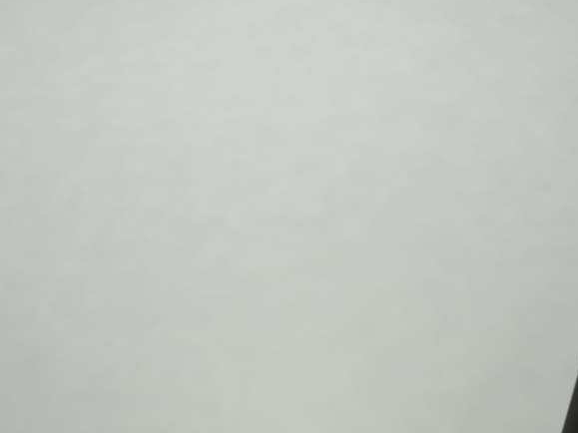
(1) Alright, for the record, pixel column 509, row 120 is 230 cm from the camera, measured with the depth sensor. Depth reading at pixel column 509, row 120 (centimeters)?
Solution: 230 cm.
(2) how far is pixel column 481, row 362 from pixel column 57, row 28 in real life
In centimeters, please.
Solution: 157 cm.
